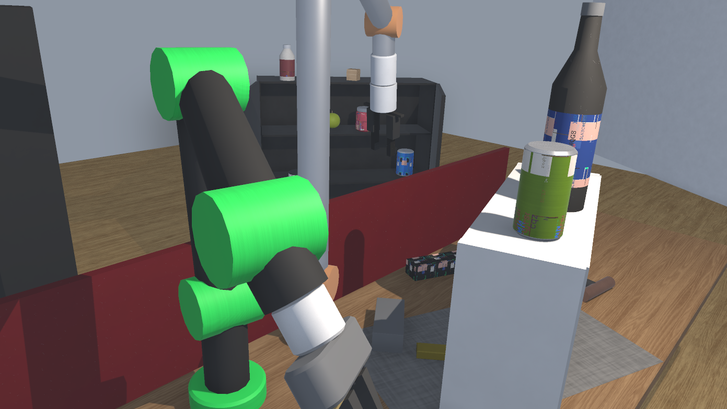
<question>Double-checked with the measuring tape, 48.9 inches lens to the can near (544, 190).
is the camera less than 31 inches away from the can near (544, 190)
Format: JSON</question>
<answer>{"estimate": false}</answer>
